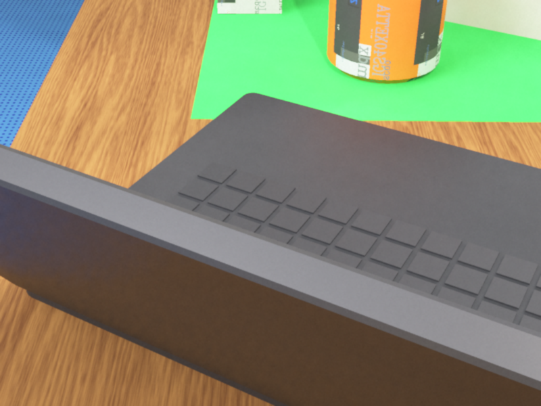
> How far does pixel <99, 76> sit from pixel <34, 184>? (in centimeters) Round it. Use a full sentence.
The distance from pixel <34, 184> to pixel <99, 76> is 44 cm.
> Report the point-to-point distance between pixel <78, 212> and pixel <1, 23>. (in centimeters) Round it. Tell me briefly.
Straight-line distance, pixel <78, 212> to pixel <1, 23>: 276 cm.
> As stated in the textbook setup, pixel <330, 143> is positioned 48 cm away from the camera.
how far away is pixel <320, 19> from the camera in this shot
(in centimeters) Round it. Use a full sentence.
In camera coordinates, pixel <320, 19> has a depth of 66 cm.
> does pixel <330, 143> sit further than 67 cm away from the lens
no
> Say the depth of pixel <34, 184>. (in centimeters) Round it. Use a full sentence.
The camera sees pixel <34, 184> at a depth of 15 cm.
